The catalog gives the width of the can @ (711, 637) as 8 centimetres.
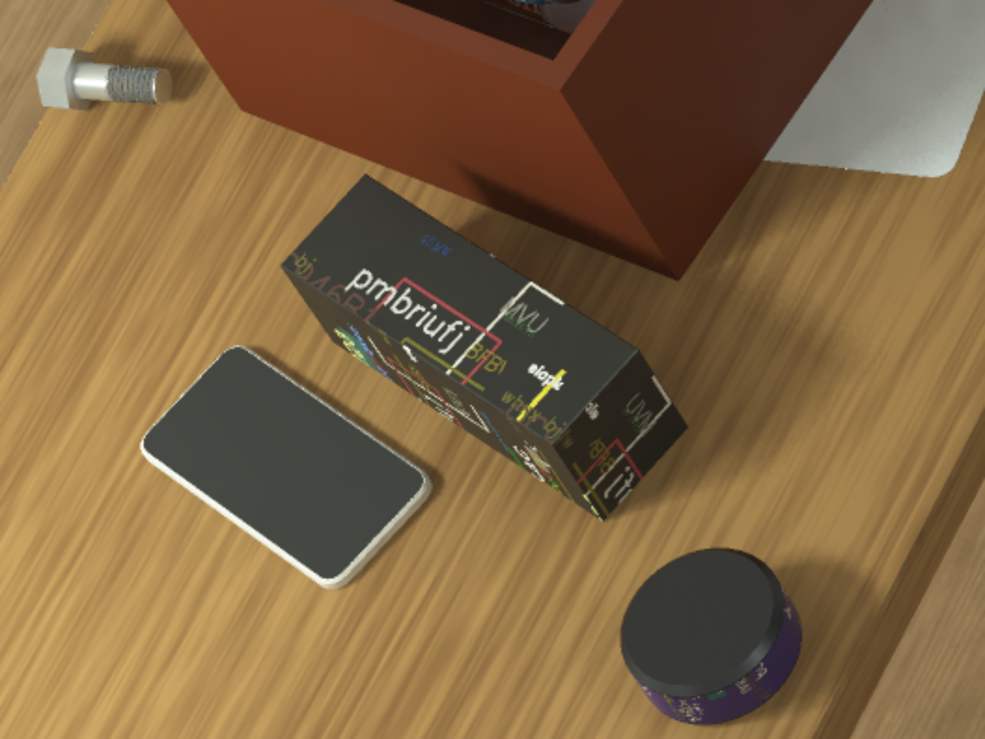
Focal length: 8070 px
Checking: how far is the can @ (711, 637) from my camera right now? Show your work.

Actual span ≈ 8.0 cm (your figure)
Edges: (638, 684), (783, 588)
Apparent span = √((783 − 638)² + (684 − 588)²) = 174 px
Distance from the camera = focal length × actual span ÷ apparent span = 8070 × 8.0 ÷ 174 = 371.0 cm
